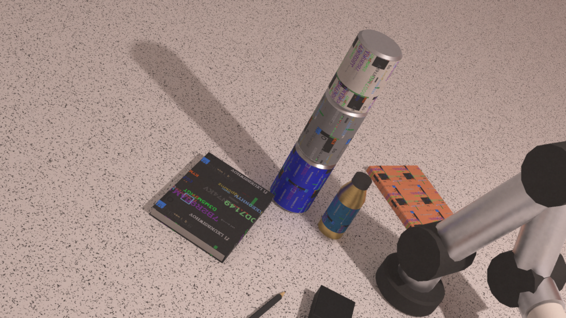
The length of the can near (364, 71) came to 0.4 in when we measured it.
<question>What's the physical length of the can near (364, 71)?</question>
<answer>That 0.4 in doesn't fit this picture. I'd estimate 0.4 feet.</answer>
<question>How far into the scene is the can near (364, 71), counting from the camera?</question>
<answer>approx. 4.2 feet</answer>
